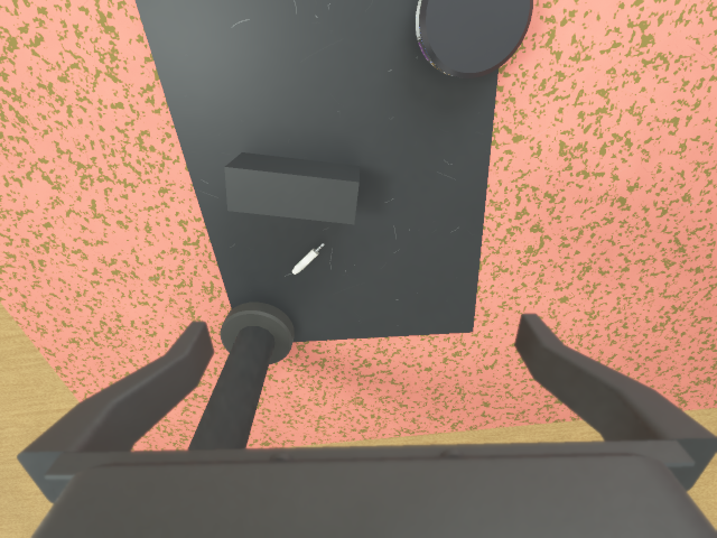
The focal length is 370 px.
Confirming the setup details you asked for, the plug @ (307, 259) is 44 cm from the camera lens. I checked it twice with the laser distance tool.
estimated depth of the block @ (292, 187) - 35 cm
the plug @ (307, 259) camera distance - 44 cm
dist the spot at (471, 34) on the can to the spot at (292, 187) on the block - 20 cm
